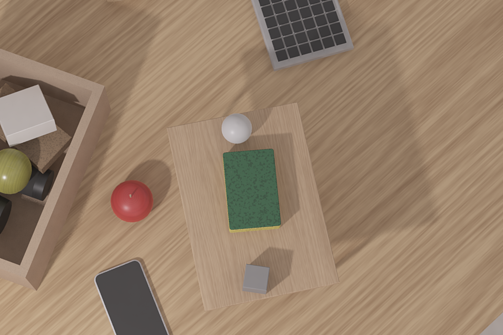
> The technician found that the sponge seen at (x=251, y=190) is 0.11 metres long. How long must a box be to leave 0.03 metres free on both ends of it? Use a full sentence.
Going by the figure you gave, it's 0.17 metres.
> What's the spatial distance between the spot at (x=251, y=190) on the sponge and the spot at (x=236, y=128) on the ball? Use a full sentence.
The spot at (x=251, y=190) on the sponge and the spot at (x=236, y=128) on the ball are 0.09 metres apart.
